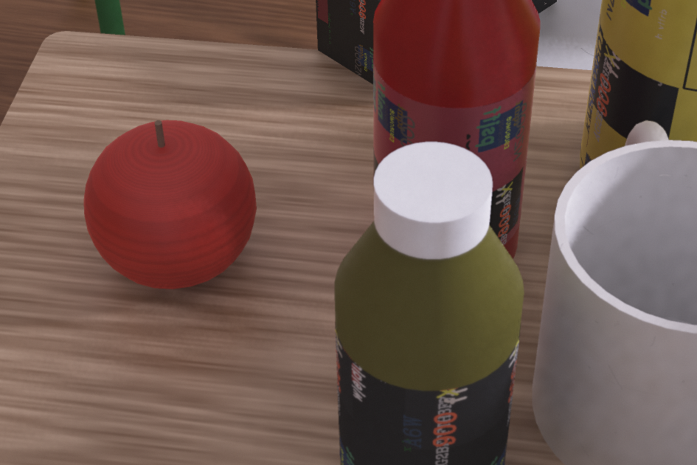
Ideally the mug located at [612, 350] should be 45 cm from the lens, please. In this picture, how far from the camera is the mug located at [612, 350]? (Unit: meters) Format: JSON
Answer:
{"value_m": 0.379}
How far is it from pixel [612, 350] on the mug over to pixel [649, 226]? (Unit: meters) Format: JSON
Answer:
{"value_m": 0.074}
